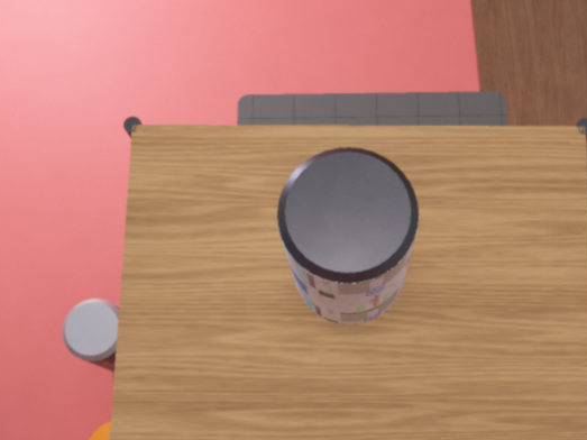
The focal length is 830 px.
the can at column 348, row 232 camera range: 38.1 cm
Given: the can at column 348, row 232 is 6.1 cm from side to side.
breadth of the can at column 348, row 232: 6.1 cm
